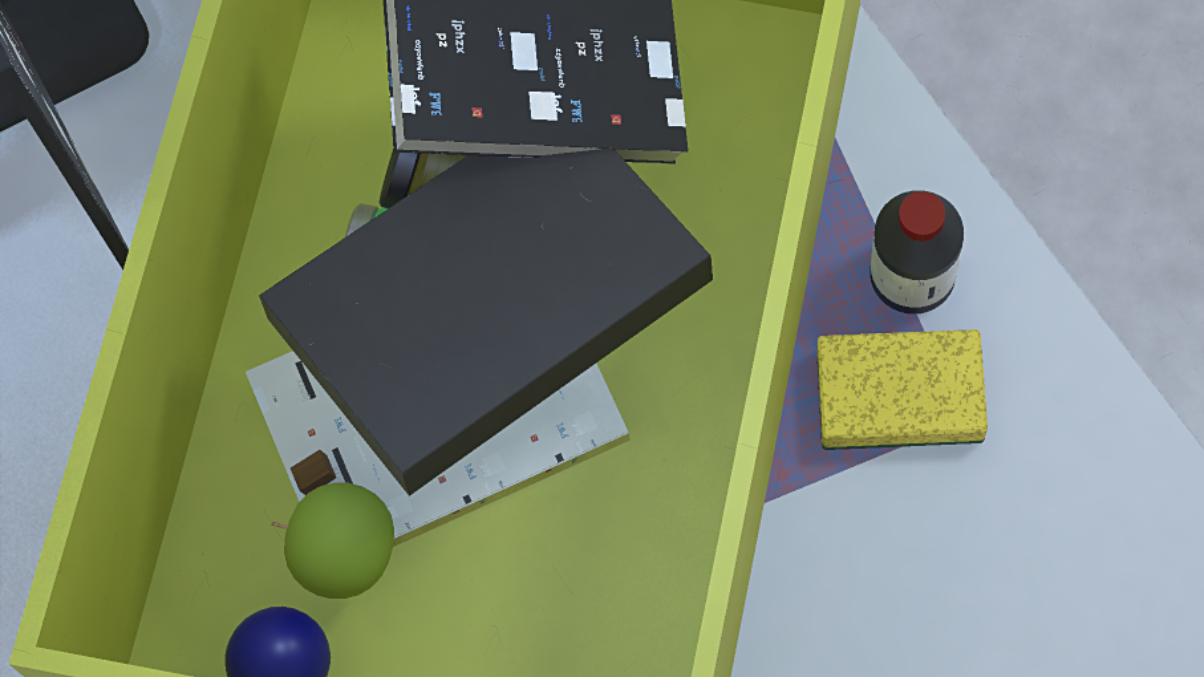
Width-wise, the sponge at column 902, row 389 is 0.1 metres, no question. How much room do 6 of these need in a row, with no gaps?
Going by the figure you gave, it's 0.6 metres.
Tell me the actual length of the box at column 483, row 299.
It's 0.31 metres long.
